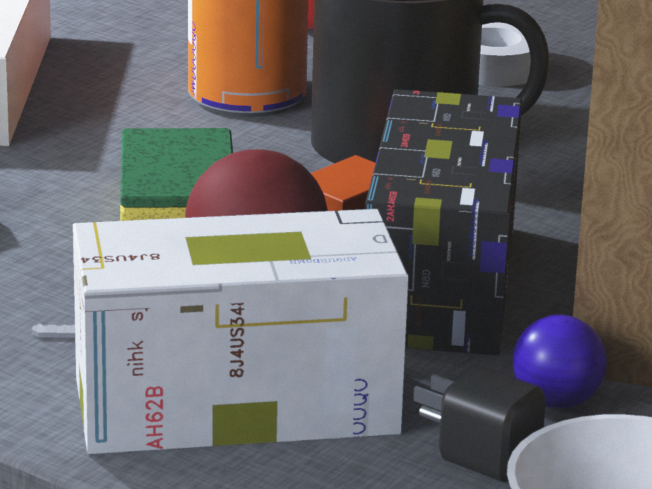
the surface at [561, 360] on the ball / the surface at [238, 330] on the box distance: 13.9 cm
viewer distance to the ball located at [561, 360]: 96.5 cm
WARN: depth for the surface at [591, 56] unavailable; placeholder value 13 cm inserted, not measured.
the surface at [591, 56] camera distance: 137 cm
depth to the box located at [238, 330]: 93.1 cm
